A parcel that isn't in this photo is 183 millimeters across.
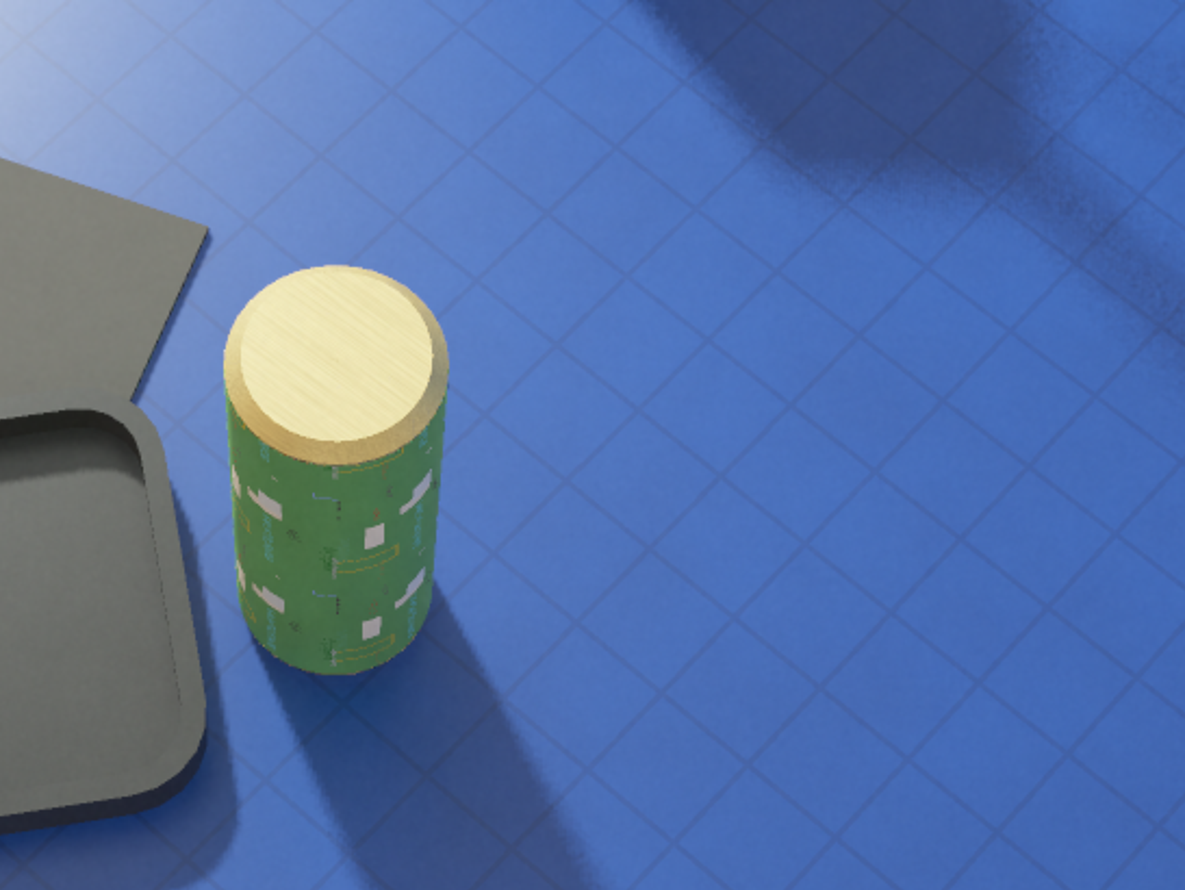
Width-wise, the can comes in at 50 millimeters.
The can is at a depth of 725 millimeters.
